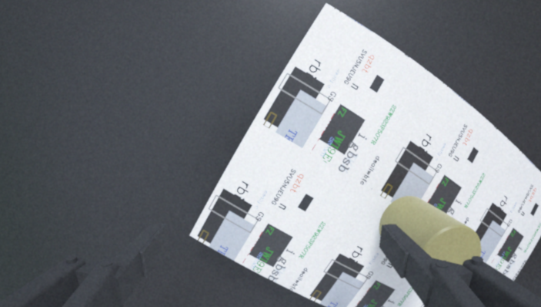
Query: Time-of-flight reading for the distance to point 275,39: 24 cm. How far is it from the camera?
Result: Depth: 24 cm.
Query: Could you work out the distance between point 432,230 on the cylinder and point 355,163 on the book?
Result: I get 8 cm.
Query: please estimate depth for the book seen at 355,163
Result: Depth: 22.3 cm.
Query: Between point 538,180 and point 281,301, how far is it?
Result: Straight line: 26.9 cm.
